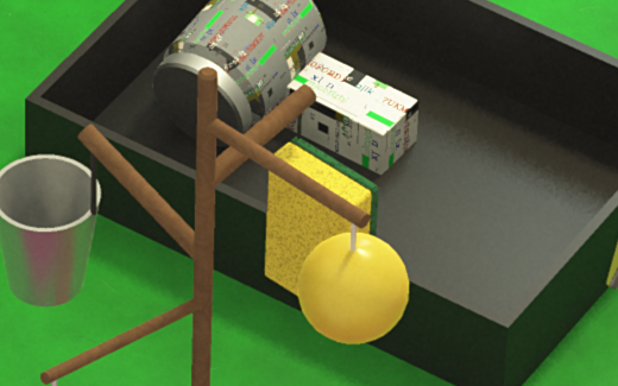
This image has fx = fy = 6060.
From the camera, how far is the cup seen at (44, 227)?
12.6 feet
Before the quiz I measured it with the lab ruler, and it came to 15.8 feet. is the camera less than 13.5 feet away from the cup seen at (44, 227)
nope
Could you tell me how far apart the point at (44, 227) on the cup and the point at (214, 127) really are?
1 foot
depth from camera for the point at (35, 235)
15.5 feet
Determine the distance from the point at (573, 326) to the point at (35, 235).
1.8 feet
